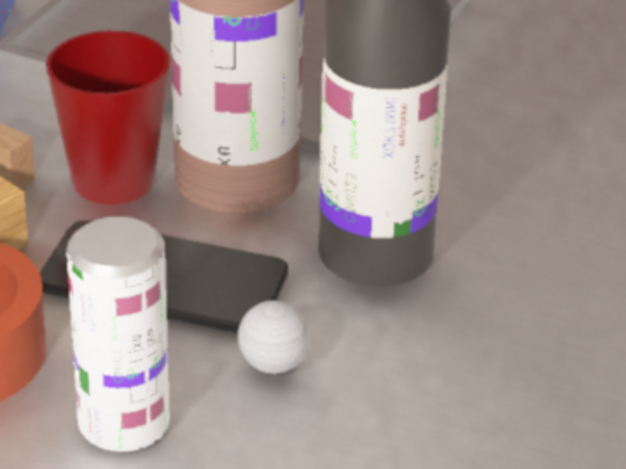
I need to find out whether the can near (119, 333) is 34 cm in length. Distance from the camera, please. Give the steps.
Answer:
Physical size: about 13.8 cm
Edge pixels: (115, 217), (122, 450)
Apparent size = sqrt((122 - 115)^2 + (450 - 217)^2) = 233 px
Focal length: about 1760 px
Depth = focal length * physical size / apparent size = 1760 * 13.8 / 233 = 104.2 cm
